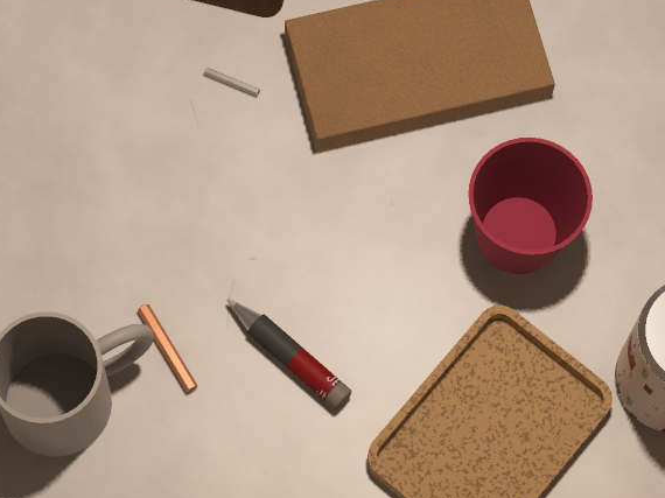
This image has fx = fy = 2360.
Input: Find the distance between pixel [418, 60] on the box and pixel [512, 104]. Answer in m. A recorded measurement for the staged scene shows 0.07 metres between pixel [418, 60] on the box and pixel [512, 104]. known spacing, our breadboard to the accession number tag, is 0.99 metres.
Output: Straight line: 0.07 metres.
